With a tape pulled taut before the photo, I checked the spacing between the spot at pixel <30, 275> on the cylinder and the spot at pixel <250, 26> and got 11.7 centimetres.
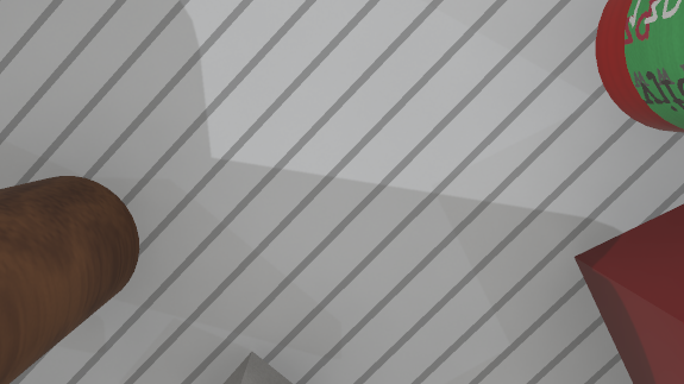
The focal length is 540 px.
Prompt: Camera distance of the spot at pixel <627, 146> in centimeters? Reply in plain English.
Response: The depth is 21.5 cm.

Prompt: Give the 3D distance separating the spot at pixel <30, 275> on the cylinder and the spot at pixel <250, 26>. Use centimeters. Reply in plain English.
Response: Straight line: 11.7 cm.

